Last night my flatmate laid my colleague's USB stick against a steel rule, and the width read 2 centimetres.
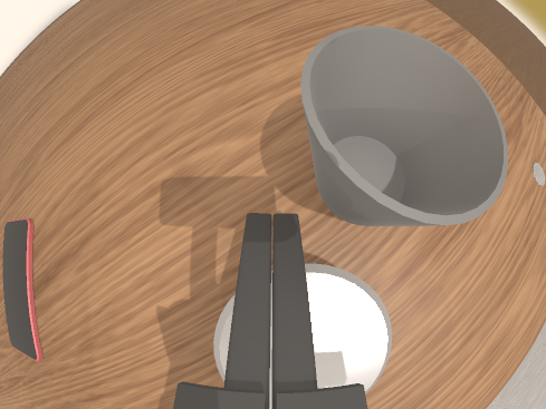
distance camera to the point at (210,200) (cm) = 15
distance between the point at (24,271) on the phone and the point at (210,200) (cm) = 21
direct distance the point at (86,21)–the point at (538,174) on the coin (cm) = 71
